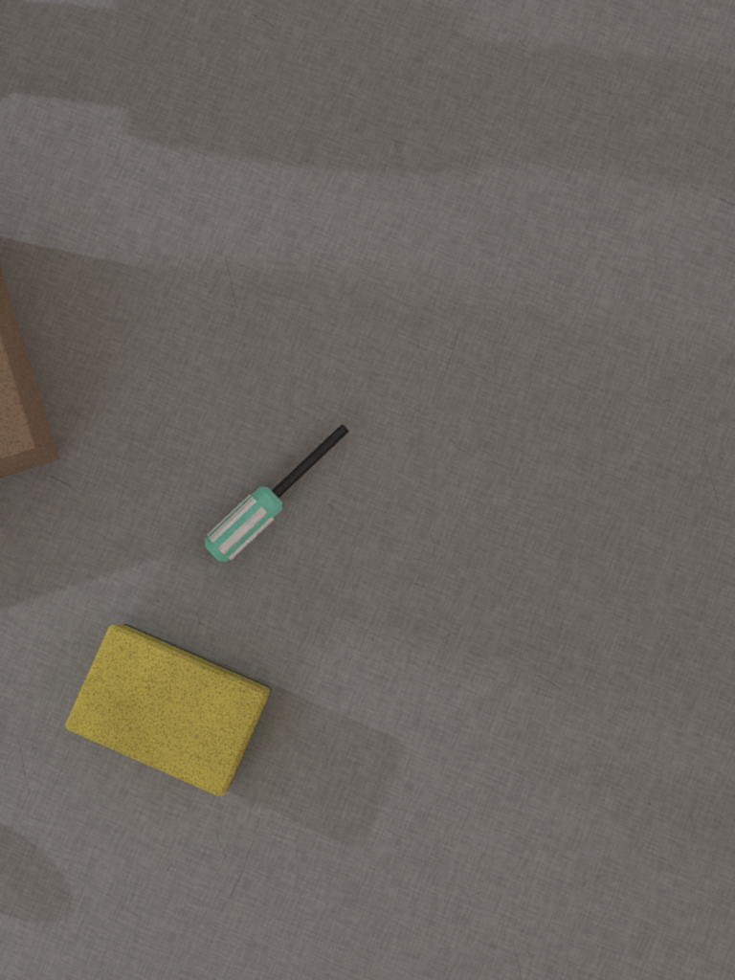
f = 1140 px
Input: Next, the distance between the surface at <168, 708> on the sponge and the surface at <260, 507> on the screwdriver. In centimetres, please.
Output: Approximately 12 centimeters.
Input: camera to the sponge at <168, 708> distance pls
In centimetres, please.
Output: Approximately 61.1 centimeters.
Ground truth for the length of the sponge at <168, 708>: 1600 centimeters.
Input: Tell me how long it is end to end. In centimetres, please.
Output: I think there's been a mix-up: it looks like 9.4 centimeters, not 1600 centimeters.
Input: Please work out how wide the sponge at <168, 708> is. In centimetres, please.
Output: Approximately 6.3 centimeters.
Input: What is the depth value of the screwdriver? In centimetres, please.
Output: Approximately 63.5 centimeters.
